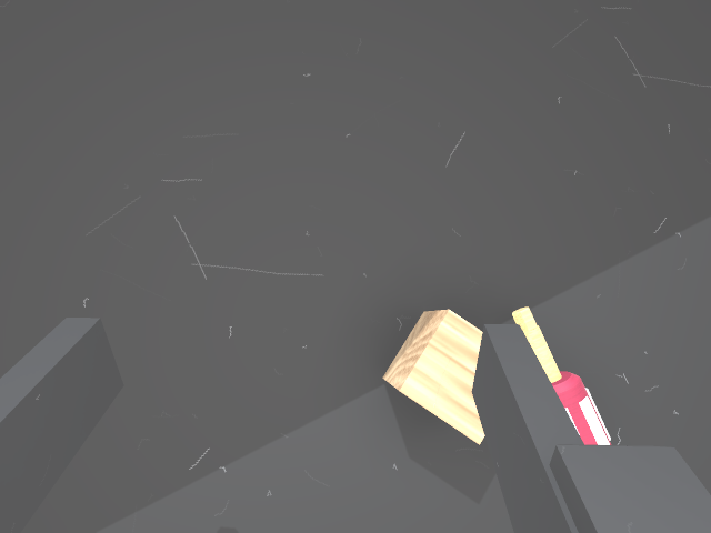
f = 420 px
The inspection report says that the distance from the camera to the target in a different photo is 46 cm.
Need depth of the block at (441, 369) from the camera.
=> The distance from the camera to the block at (441, 369) is 17 cm.
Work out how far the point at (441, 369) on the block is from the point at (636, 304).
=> Between the point at (441, 369) on the block and the point at (636, 304), the distance is 13.1 cm.
